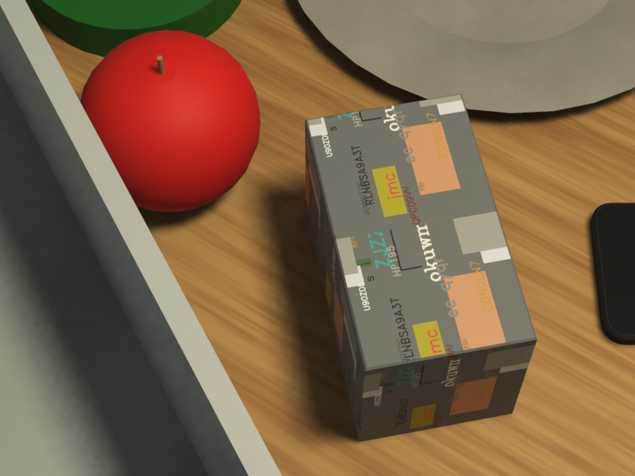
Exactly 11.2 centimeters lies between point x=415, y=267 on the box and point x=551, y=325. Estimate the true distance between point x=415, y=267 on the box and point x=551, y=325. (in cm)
11.2 centimetres

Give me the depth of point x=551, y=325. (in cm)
68.7 centimetres

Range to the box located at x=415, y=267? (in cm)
60.7 centimetres

